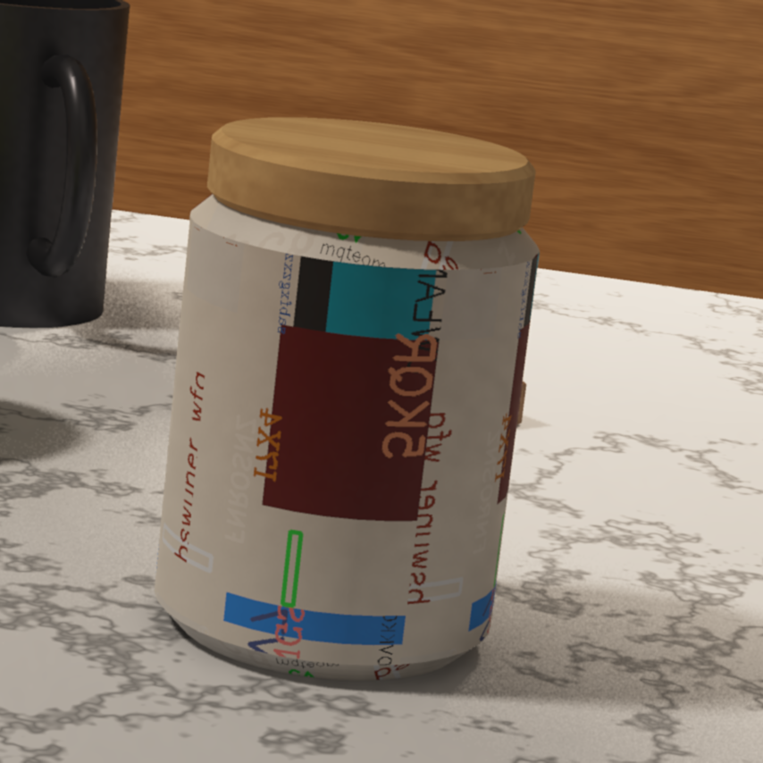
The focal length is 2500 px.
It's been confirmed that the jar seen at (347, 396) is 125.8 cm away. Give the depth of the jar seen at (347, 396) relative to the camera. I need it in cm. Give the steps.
Depth = 125.8 cm, as given
There's nothing to calculate: the depth is 125.8 cm.
